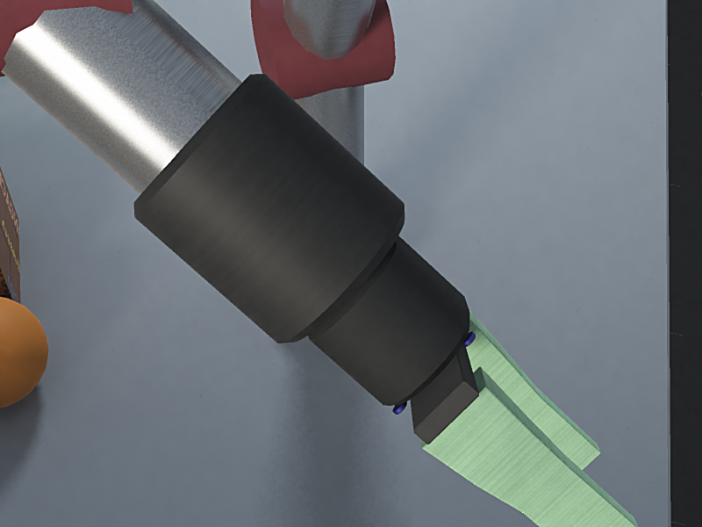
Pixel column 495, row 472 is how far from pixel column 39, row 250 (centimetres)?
51.4
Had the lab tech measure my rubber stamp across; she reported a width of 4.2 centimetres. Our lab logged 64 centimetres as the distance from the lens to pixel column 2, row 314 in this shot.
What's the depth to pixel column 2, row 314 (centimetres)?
64
